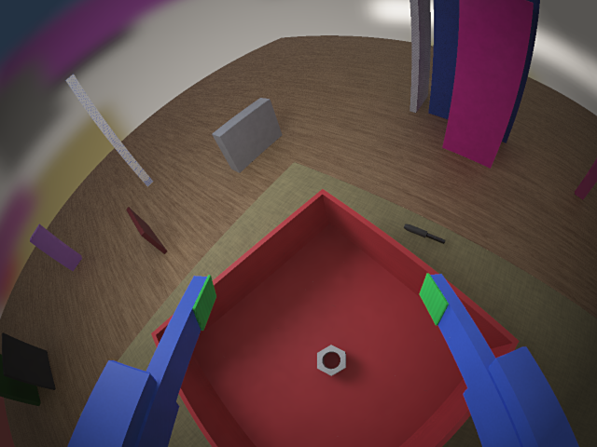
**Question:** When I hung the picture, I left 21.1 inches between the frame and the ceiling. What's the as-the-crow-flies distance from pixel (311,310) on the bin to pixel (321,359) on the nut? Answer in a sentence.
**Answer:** The segment joining pixel (311,310) on the bin and pixel (321,359) on the nut has a length of 2.7 inches.

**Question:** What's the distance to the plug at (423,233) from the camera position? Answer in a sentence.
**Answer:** Relative to the camera, the plug at (423,233) sits at a depth of 12.2 inches.

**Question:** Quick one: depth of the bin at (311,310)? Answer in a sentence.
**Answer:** The bin at (311,310) has a depth from the camera of 11.6 inches.

